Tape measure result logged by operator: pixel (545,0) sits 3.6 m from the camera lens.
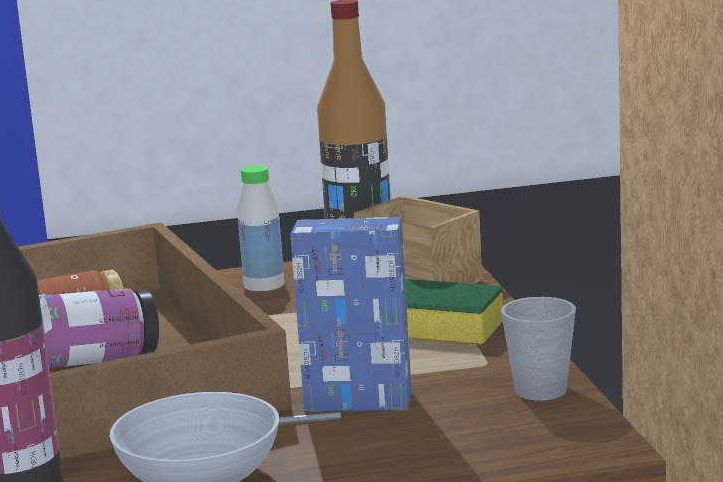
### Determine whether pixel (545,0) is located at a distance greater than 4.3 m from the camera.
no

